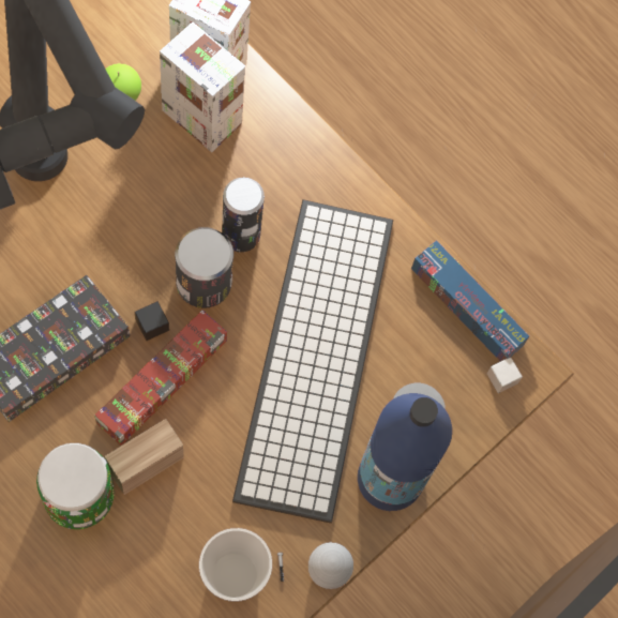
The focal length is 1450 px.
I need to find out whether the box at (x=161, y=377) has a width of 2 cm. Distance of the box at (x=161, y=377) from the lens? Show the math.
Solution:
Real size ≈ 5.2 cm
Edges: (147, 363), (175, 391)
Size in the image = √((175 − 147)² + (391 − 363)²) = 40 px
Depth = focal length × real size ÷ size in the image = 1450 × 5.2 ÷ 40 = 188.5 cm
